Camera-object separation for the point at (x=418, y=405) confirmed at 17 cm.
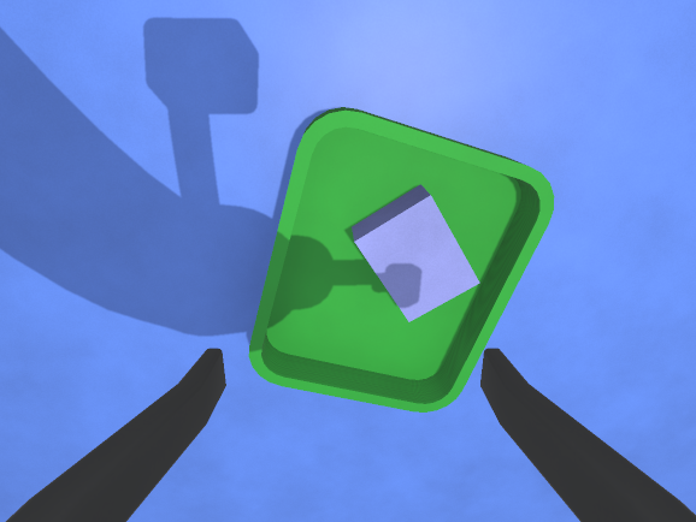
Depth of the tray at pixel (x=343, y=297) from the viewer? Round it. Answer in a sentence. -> The depth is 16 cm.
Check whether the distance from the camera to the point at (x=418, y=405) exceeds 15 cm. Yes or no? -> Yes.
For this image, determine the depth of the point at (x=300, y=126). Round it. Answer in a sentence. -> That's 14 cm.
